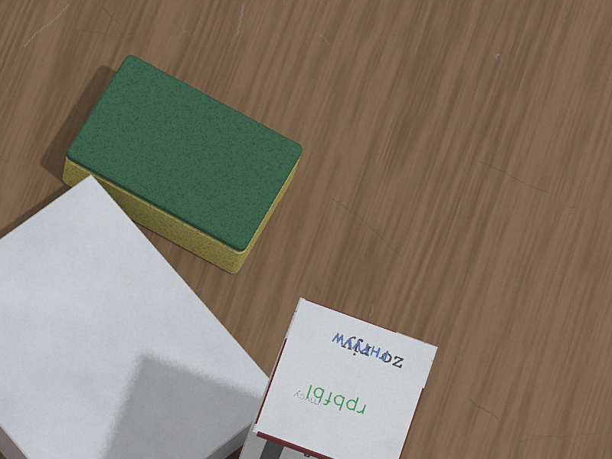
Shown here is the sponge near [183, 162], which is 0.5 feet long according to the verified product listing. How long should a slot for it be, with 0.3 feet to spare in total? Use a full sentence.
It works out to 0.8 feet.
